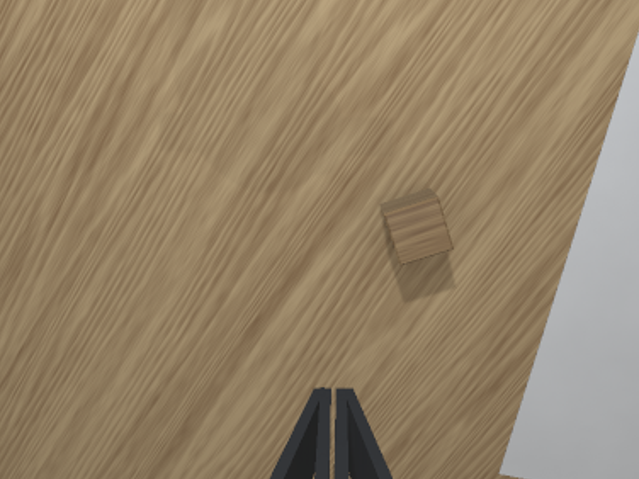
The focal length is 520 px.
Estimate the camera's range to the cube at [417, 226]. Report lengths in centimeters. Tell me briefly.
30 cm.
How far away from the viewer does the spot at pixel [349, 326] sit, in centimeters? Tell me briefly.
Looks like 35.4 cm.
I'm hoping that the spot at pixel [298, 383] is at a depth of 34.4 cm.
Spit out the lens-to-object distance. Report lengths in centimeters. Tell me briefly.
About 36.6 cm from the camera.
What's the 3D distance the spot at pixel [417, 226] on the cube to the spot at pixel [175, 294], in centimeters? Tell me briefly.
Looks like 16.8 cm.
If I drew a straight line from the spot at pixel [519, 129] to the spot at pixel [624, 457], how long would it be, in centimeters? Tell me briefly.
Looks like 24.8 cm.
